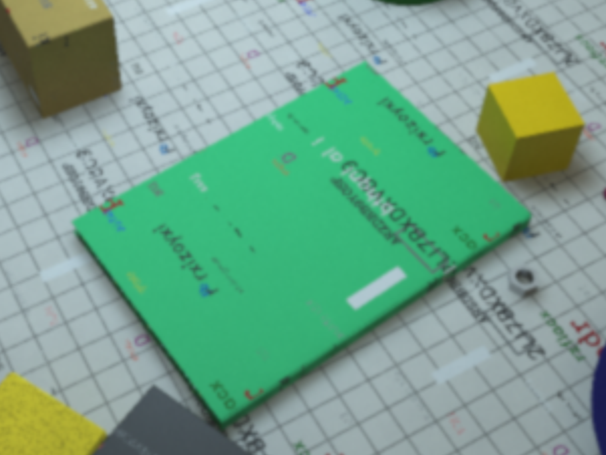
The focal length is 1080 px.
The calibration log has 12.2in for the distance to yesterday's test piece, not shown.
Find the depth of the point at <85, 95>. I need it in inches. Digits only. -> 27.6
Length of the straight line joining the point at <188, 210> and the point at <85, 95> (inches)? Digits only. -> 4.7
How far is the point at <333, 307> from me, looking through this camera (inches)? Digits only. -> 24.3
